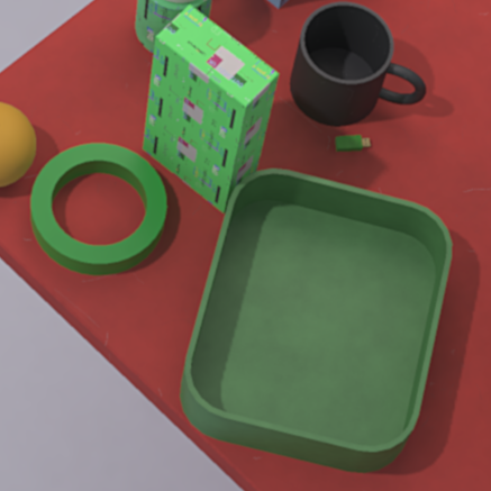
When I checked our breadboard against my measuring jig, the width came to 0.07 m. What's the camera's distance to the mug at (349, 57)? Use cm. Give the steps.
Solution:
True size: about 9.1 cm
Endpoints: (290, 81), (393, 46)
Size in pixels = sqrt((393 - 290)^2 + (81 - 46)^2) = 109 px
Focal length: about 2000 px
Distance from the camera = focal length * true size / size in pixels = 2000 * 9.1 / 109 = 167.0 cm
